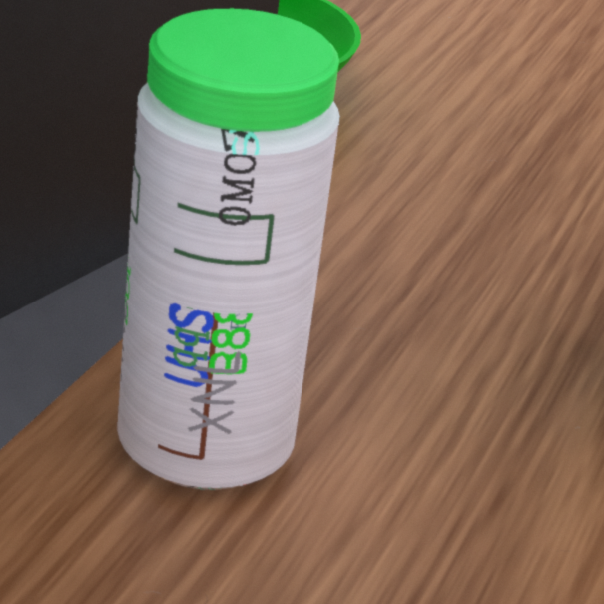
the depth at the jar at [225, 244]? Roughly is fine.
~18 inches
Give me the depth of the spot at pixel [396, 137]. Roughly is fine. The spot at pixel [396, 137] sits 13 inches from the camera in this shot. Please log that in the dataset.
13 inches
